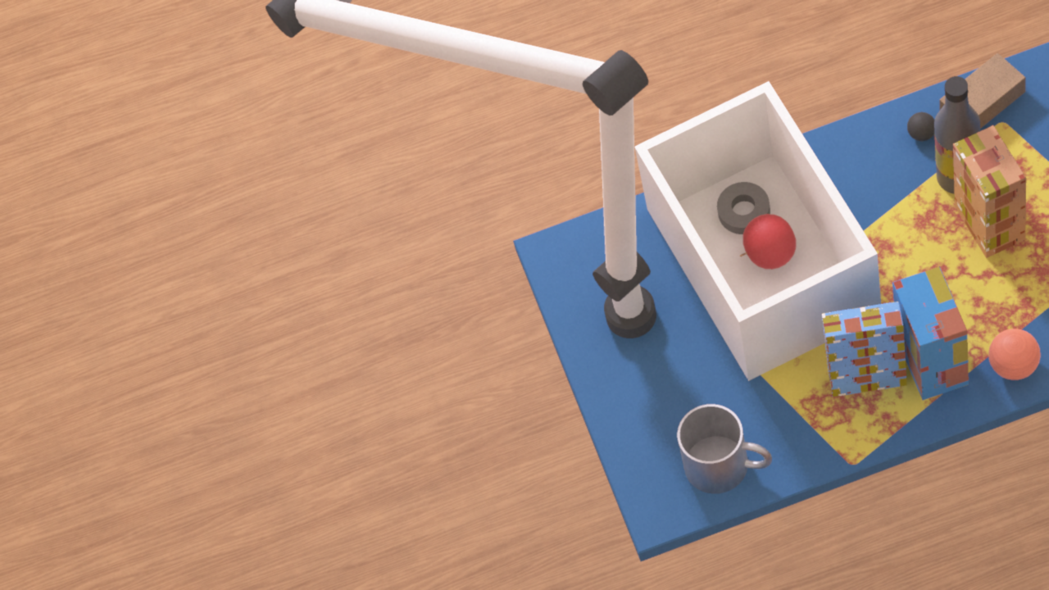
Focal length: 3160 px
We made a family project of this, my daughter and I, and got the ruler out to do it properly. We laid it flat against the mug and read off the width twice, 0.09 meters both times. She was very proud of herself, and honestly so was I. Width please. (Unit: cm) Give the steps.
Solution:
True size: about 9.0 cm (as stated)
Answer: 9.0 cm
